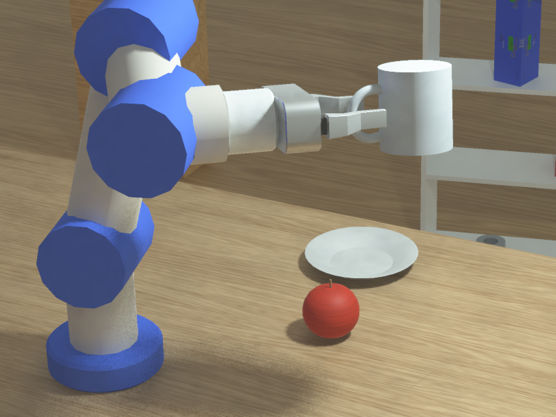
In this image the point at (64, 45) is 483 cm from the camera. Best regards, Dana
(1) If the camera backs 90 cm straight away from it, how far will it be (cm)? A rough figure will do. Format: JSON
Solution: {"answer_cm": 573}
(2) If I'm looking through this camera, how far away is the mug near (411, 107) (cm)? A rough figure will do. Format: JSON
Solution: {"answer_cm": 167}
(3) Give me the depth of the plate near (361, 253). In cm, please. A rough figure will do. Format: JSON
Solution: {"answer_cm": 213}
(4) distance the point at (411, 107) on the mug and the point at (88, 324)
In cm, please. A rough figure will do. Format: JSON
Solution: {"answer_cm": 45}
